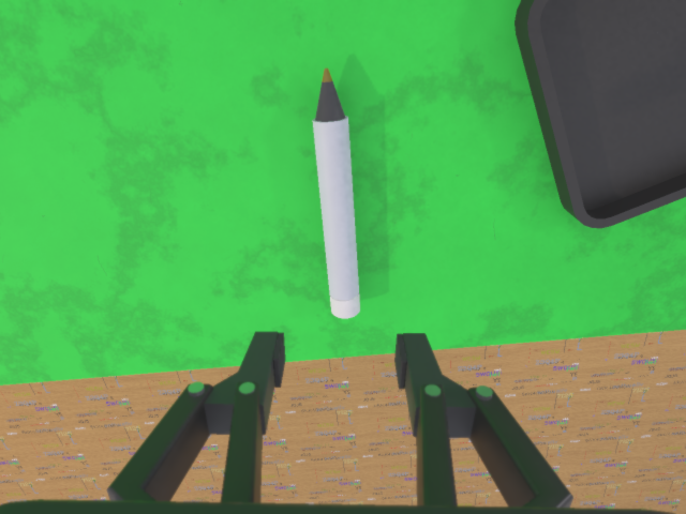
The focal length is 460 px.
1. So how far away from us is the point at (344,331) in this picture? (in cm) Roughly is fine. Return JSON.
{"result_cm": 31}
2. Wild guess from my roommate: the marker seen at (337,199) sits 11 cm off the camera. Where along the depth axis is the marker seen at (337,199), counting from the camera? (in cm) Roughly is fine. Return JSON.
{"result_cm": 25}
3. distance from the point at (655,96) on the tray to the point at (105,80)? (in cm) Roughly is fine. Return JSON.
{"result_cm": 29}
